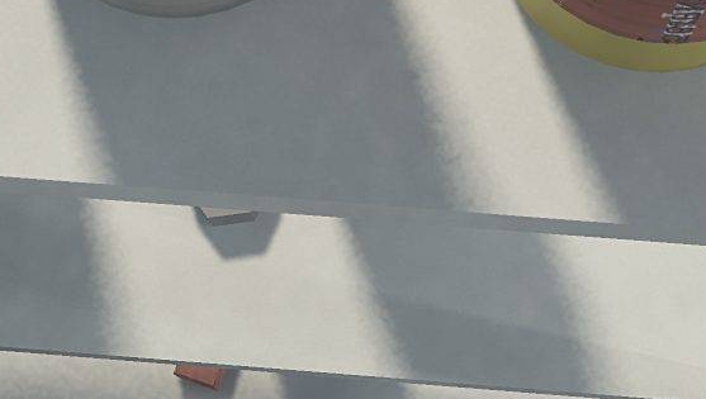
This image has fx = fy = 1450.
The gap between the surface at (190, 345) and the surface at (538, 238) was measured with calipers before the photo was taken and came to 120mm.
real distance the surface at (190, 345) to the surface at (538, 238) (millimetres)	120
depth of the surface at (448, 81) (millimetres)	248
